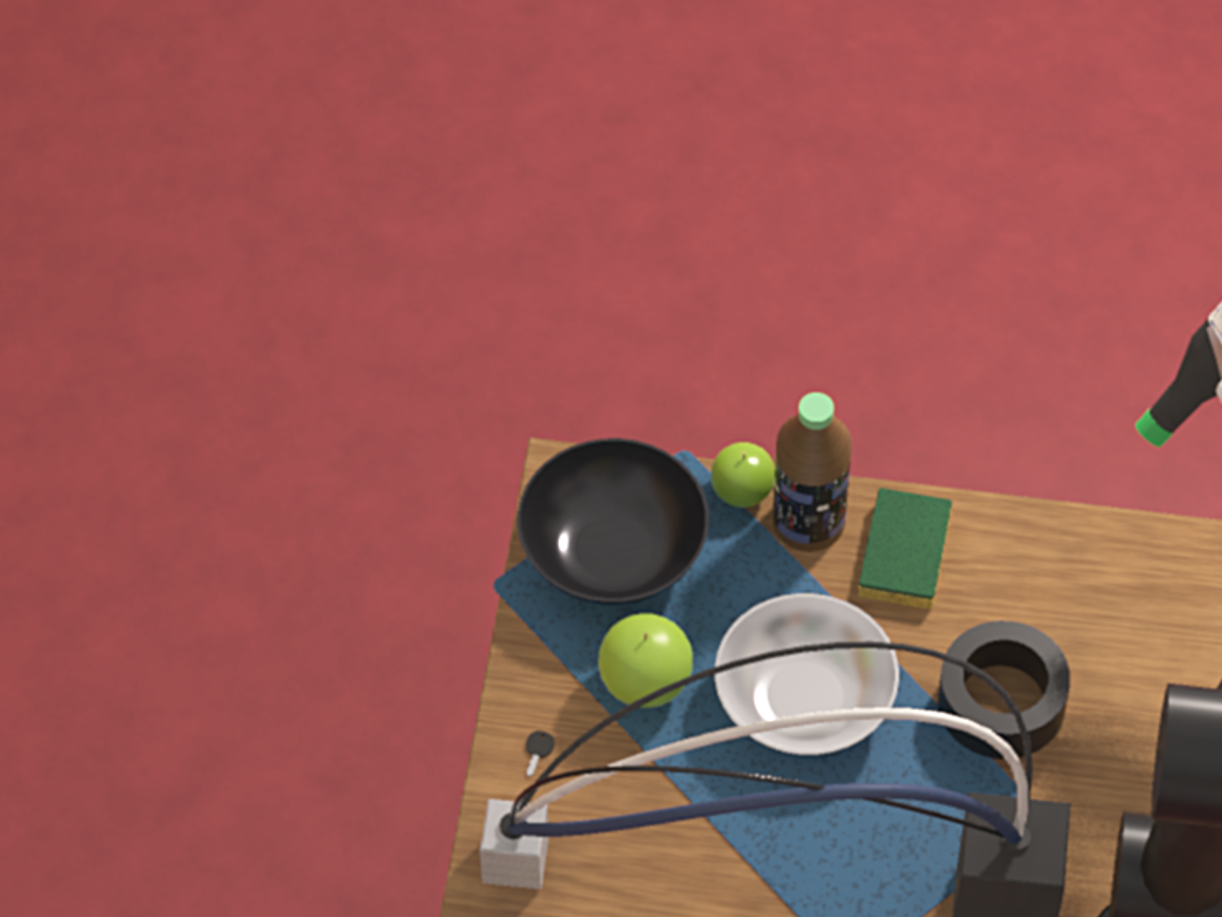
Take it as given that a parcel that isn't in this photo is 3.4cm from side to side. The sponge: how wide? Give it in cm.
Roughly 7cm
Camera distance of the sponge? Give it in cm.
Roughly 358cm
